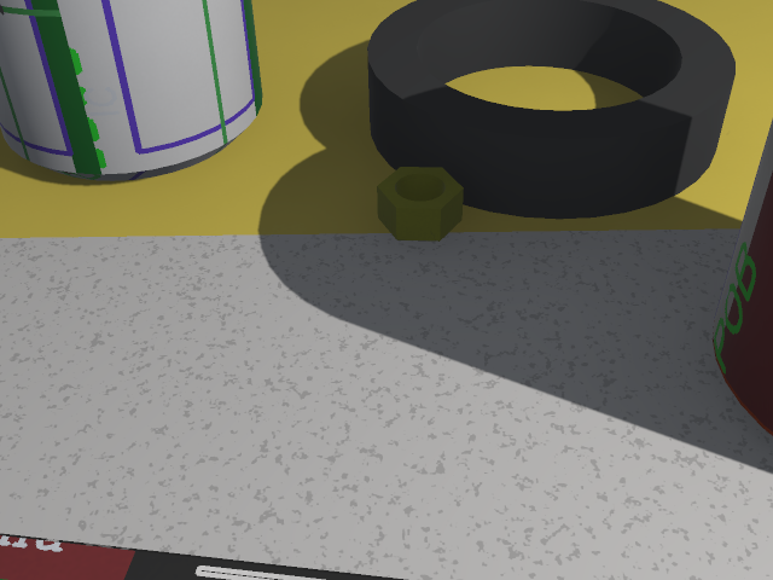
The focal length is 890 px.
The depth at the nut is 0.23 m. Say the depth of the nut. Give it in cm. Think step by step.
Distance: about 23.0 cm (as stated)
There's nothing to calculate: the depth is 23.0 cm.
